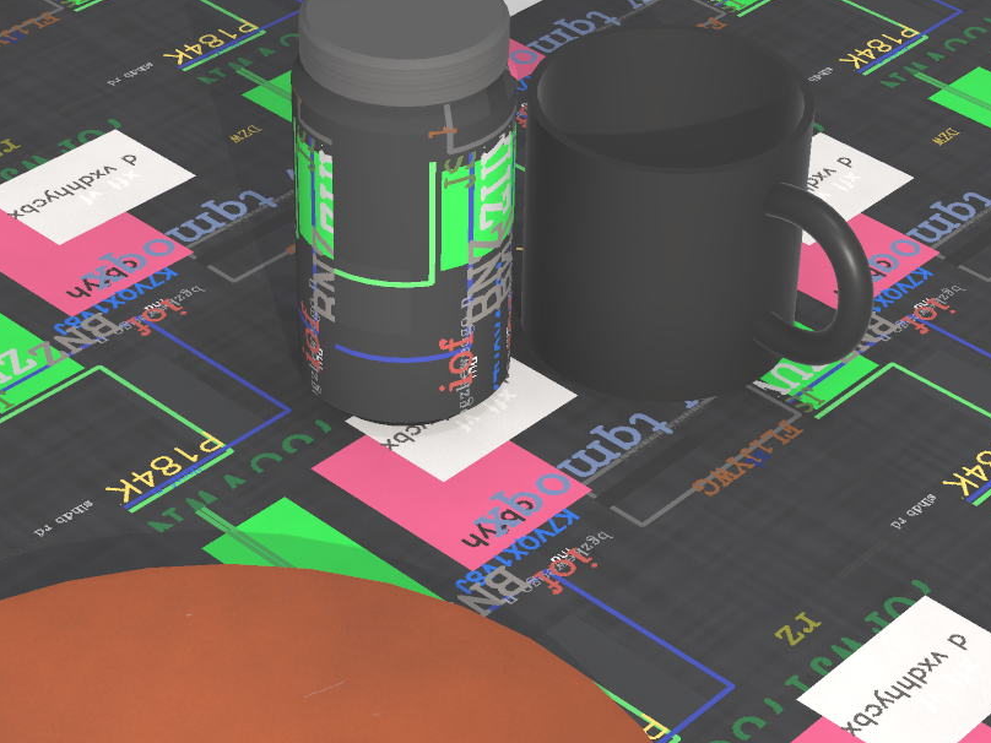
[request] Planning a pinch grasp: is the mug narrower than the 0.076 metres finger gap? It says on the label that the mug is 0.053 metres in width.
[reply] yes
